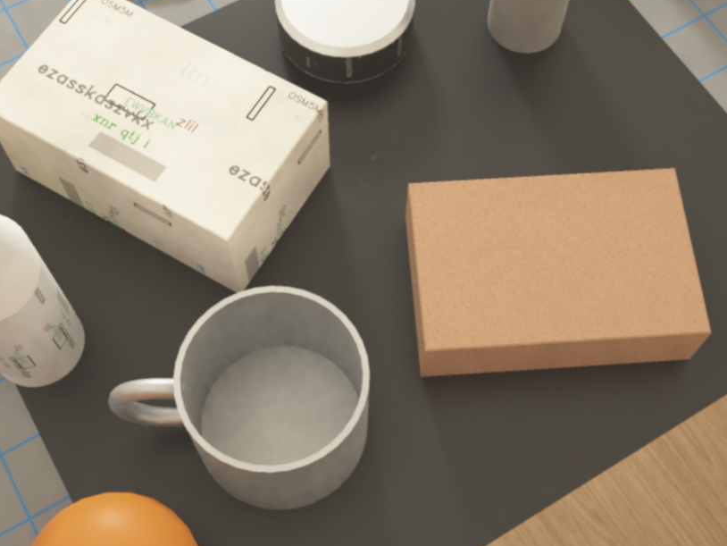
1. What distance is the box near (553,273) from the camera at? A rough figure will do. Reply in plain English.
About 0.56 m from the camera.
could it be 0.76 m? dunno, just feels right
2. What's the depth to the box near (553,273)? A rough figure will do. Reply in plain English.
Somewhere near 0.56 m.
